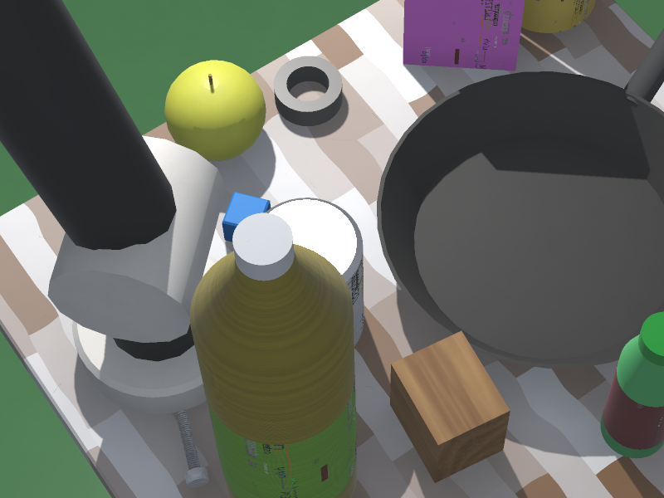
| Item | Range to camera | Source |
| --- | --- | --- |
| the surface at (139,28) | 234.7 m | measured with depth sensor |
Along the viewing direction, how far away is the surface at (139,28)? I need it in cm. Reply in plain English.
It looks closer to 234.7 cm, so I'd double-check that 234.7 m.
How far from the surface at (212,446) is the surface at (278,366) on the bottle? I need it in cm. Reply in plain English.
My estimate is 25.7 cm.
